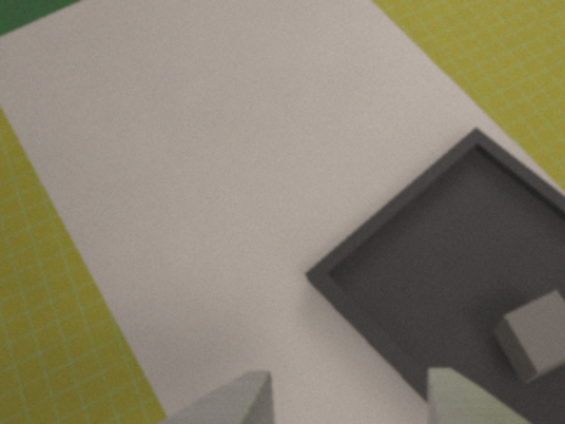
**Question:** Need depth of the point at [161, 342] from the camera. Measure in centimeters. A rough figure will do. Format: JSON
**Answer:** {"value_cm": 27}

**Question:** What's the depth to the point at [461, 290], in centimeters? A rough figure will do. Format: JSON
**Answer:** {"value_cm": 25}

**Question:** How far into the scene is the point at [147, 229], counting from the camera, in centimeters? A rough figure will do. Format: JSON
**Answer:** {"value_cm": 30}

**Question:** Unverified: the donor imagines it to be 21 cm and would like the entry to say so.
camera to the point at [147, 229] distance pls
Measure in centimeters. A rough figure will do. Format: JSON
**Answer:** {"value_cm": 30}

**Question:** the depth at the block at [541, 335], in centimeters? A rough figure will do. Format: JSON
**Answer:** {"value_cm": 21}

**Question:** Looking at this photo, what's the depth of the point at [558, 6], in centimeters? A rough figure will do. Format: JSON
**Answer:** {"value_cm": 33}

